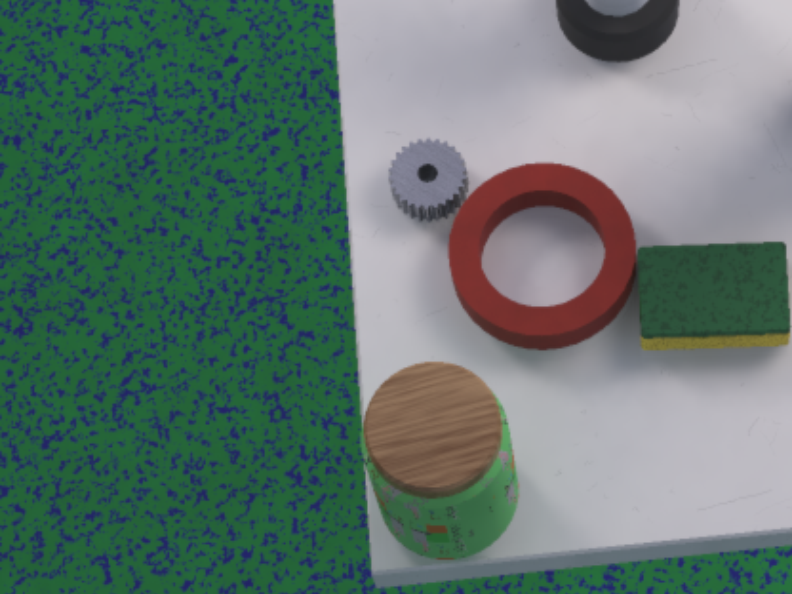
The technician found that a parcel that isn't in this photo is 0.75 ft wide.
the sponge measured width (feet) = 0.2
